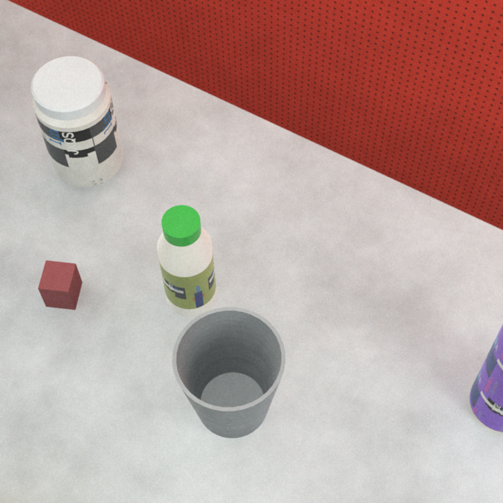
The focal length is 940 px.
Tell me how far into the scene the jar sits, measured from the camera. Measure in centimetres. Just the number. 79.5
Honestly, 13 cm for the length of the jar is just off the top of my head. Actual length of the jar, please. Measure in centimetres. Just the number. 12.3
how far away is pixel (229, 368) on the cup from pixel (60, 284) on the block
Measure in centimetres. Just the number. 15.9
